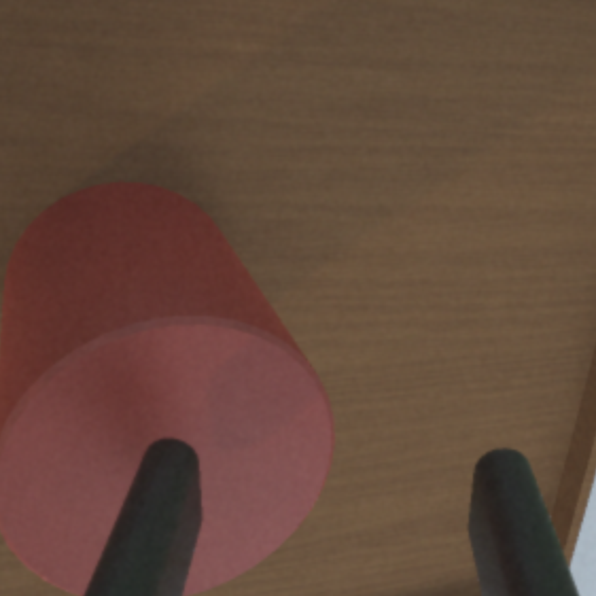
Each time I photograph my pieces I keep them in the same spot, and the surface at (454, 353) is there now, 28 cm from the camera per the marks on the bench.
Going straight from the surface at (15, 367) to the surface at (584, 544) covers 31 cm.
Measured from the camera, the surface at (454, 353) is 28 cm away.
